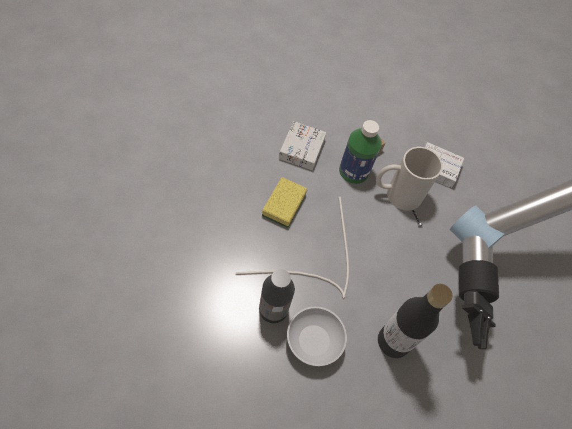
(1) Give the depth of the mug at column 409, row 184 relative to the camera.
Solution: 97.8 cm
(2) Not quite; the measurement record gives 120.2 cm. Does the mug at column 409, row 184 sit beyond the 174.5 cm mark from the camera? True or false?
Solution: false
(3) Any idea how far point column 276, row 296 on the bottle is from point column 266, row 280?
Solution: 4 cm
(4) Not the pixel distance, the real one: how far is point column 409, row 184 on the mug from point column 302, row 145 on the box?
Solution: 28.9 cm
